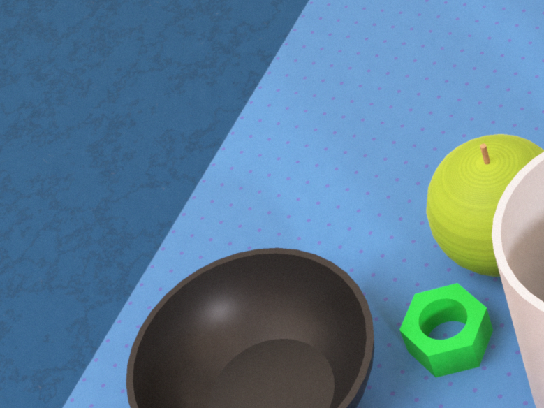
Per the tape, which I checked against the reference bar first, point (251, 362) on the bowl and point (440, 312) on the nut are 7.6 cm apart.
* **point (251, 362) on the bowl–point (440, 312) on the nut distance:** 7.6 cm
